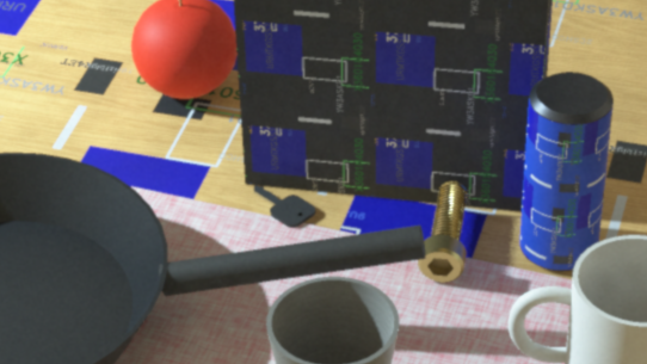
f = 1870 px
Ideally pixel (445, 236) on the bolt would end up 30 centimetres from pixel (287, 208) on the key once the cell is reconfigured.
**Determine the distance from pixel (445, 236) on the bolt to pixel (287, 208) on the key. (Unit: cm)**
12.8 cm

